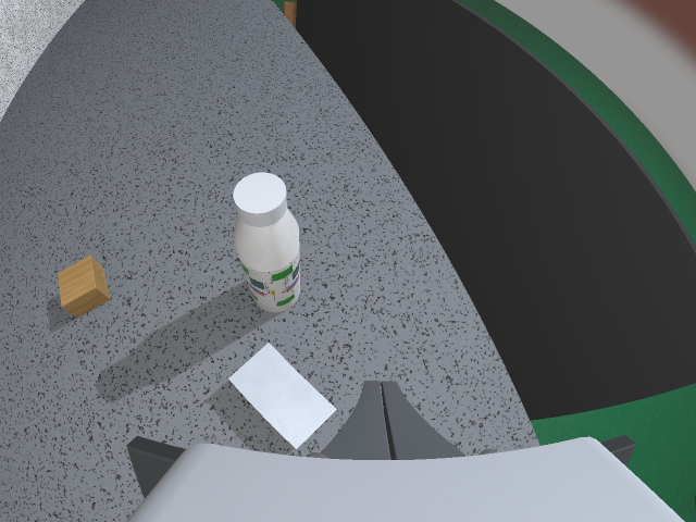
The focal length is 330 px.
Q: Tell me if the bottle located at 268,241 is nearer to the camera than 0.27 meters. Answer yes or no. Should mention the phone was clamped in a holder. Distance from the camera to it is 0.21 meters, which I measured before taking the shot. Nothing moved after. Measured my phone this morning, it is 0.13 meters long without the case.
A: Yes
